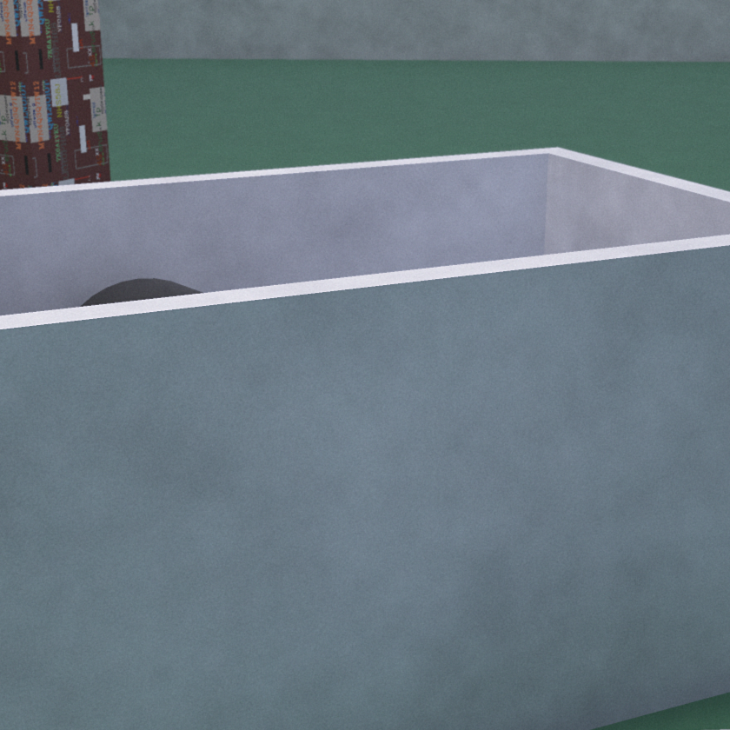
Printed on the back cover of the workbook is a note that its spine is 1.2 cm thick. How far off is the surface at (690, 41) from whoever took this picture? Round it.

289 cm

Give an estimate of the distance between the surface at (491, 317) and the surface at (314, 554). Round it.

9 cm

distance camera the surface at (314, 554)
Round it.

39 cm

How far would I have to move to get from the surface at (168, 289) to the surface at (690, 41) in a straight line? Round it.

264 cm

